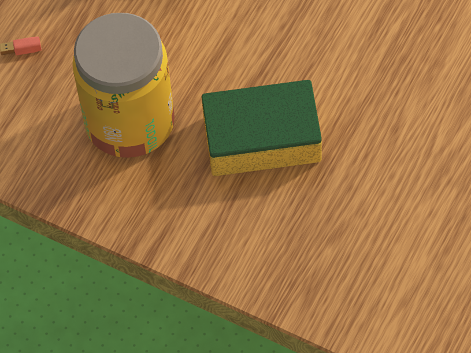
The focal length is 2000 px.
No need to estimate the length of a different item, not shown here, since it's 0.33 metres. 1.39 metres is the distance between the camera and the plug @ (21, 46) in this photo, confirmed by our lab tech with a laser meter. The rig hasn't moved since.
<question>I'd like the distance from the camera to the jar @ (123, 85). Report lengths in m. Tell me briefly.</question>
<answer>The depth of the jar @ (123, 85) is 1.28 metres.</answer>
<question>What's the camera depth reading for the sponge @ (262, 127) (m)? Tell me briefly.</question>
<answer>The camera depth at the sponge @ (262, 127) is 1.33 metres.</answer>
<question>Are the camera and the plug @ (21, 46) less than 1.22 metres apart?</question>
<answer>Nope.</answer>
